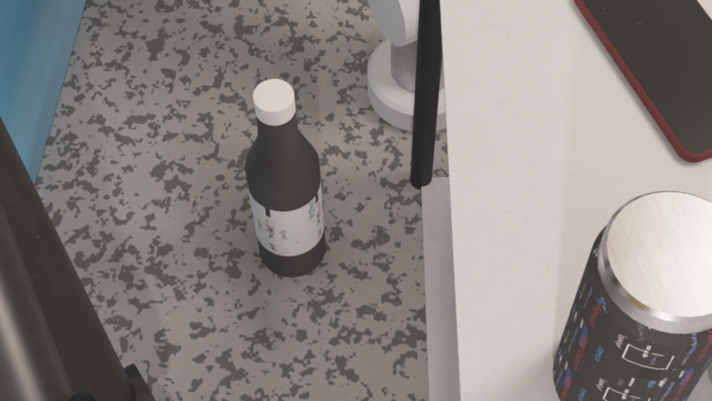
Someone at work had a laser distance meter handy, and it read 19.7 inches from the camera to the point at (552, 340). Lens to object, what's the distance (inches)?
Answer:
19.7
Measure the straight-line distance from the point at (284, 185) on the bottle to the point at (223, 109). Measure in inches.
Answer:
7.5
